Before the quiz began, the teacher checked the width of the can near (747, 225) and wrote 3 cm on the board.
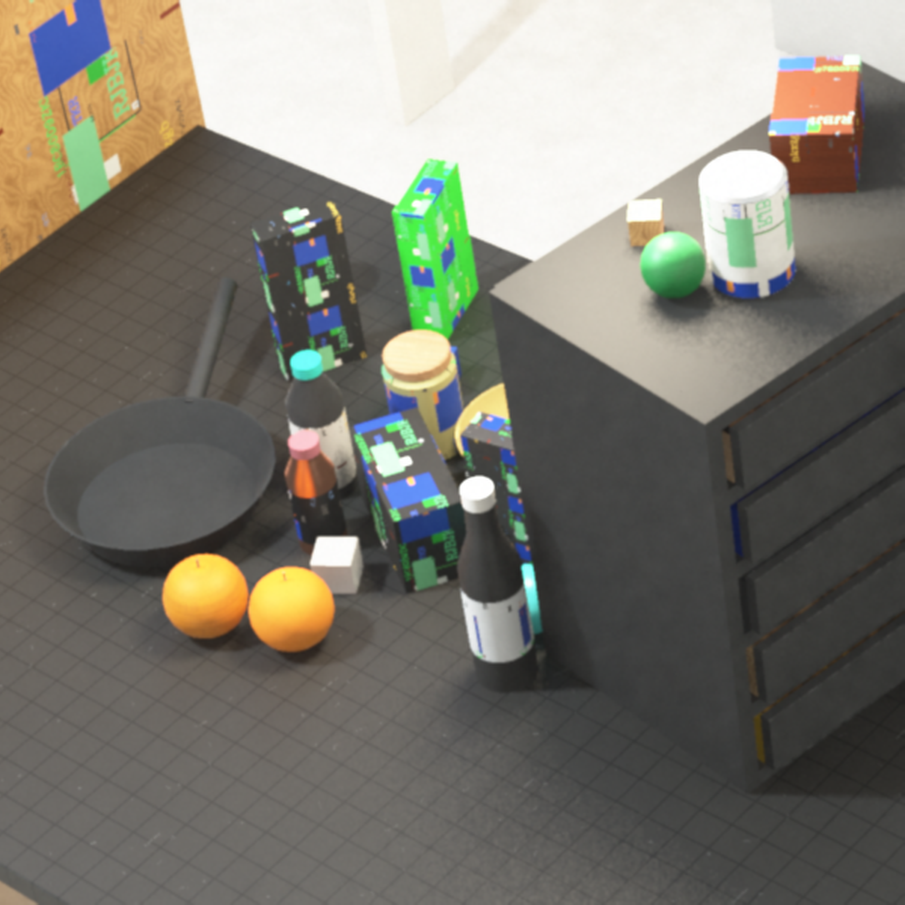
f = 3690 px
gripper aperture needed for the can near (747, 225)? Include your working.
Real size = 3.0 cm (from the question)
No estimate is needed, so the answer is 3.0 cm.
